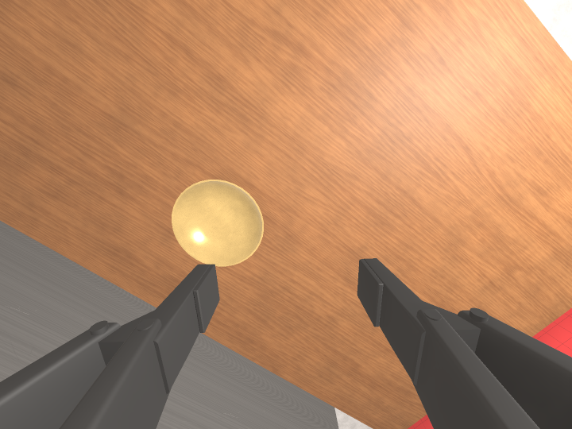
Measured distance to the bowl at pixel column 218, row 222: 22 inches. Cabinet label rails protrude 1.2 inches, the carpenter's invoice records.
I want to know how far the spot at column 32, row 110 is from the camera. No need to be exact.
That's 19 inches.
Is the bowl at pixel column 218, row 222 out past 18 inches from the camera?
yes
